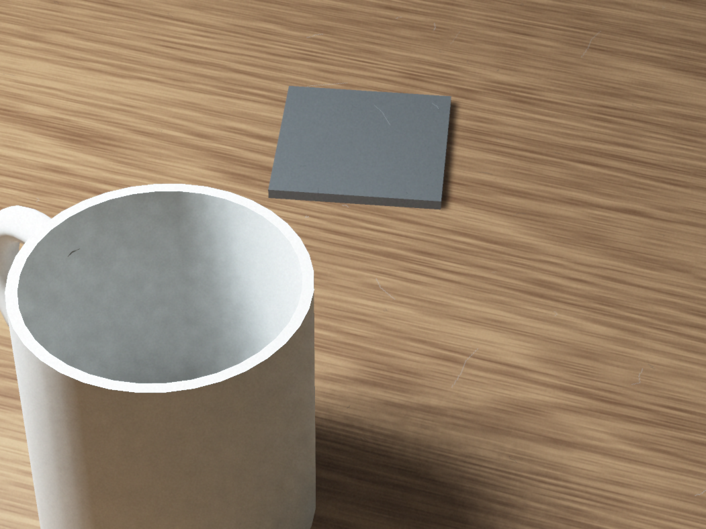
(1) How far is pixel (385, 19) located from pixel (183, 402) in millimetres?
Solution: 291
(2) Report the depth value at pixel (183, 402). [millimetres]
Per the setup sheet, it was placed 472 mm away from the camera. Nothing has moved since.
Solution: 472
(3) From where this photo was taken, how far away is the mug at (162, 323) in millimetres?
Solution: 557
